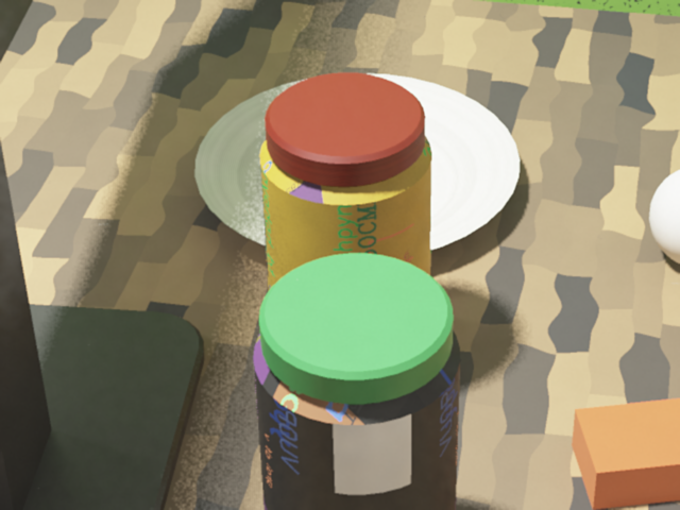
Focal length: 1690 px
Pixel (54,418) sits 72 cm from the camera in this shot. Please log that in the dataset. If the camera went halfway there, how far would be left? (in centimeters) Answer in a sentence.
Going by the figure you gave, it's 36 centimetres.

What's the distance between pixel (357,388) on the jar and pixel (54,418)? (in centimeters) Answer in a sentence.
In the real scene, pixel (357,388) on the jar and pixel (54,418) are separated by 20.4 centimetres, point to point.

